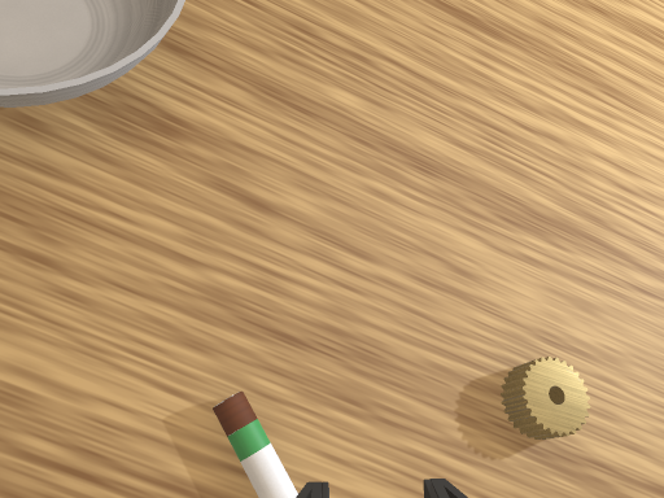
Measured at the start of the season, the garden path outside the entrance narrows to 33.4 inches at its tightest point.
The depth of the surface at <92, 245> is 10.2 inches.
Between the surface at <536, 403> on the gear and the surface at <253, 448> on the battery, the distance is 5.3 inches.
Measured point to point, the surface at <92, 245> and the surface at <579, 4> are 15.3 inches apart.
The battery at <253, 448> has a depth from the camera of 9.2 inches.
